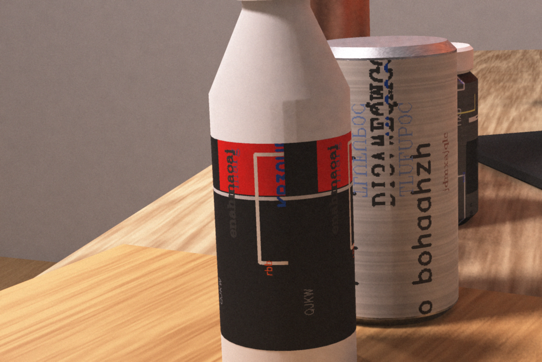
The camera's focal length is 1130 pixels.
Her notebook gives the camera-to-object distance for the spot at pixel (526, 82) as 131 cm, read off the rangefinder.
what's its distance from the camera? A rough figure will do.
131 cm
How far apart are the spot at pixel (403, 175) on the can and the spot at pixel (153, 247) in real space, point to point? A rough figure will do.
about 21 cm
